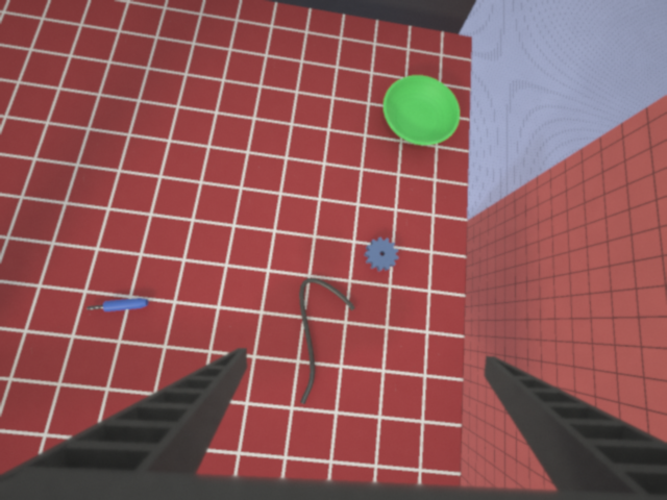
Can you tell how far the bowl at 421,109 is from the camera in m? 0.436 m
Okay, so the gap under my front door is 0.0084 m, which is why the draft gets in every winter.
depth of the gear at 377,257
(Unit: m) 0.382 m
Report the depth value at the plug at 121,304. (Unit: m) 0.347 m
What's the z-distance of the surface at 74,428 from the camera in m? 0.329 m
